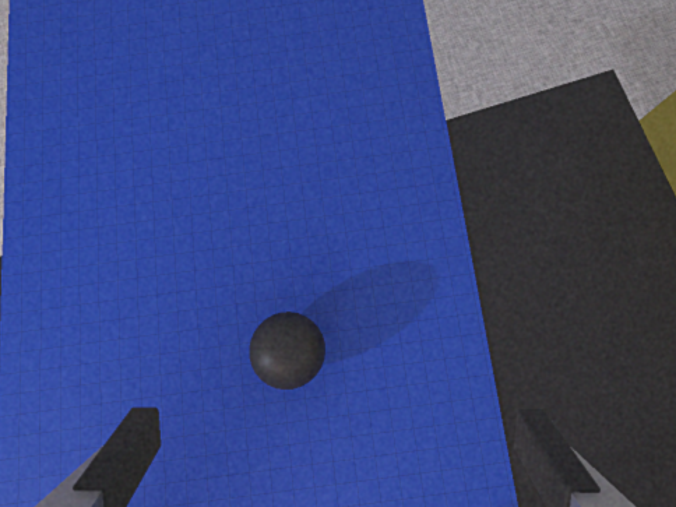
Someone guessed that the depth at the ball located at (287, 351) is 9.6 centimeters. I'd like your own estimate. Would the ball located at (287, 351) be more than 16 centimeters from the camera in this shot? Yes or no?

yes

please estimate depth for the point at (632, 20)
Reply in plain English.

The depth is 126.3 centimeters.

